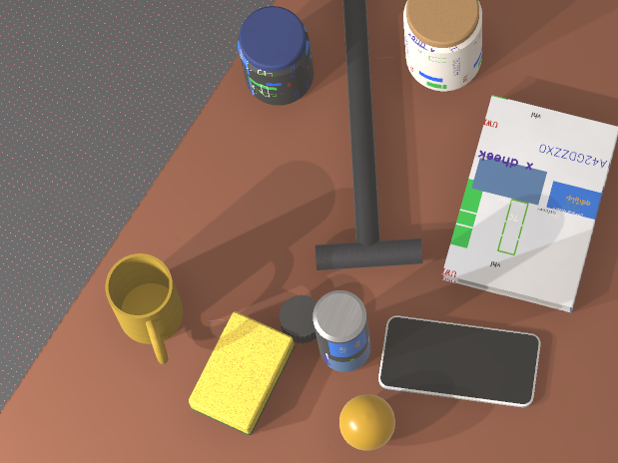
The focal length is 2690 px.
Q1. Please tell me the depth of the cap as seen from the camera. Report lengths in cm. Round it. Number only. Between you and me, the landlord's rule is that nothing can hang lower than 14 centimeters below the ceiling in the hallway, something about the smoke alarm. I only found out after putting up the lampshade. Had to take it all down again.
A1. 276

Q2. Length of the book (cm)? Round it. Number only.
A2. 21

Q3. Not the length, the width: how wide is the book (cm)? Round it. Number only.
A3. 14

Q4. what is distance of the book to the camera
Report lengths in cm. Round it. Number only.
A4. 280

